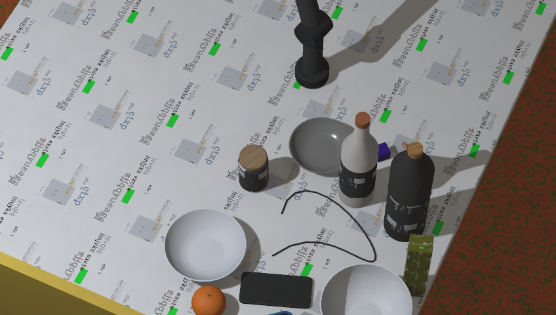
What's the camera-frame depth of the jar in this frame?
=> 10.8 ft
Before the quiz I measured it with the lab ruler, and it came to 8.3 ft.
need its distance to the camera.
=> 8.3 ft
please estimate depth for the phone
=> 8.2 ft
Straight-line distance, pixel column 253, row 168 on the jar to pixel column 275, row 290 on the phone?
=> 0.7 ft
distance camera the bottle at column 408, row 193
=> 7.9 ft
